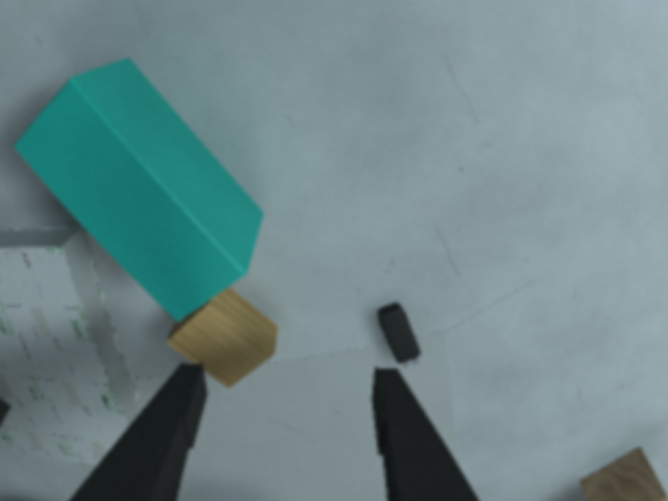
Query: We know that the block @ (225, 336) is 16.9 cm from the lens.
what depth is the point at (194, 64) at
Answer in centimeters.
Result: The camera is 14.1 cm from the point at (194, 64).
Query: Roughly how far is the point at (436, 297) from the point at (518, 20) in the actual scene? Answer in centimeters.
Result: I get 10.2 cm.
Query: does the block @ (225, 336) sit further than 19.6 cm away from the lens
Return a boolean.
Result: False
